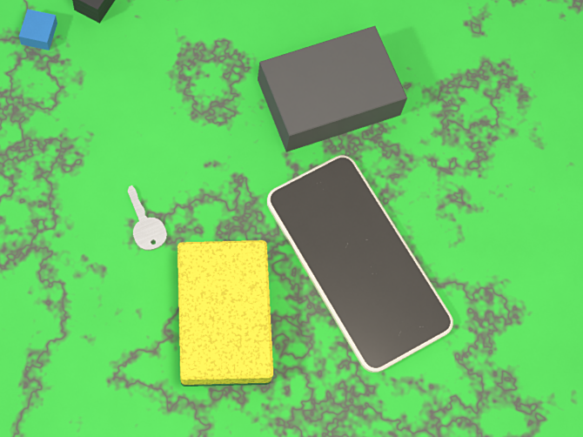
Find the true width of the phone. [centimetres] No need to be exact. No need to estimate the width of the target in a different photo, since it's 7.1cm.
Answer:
roughly 7cm
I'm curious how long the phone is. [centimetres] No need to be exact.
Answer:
roughly 15cm
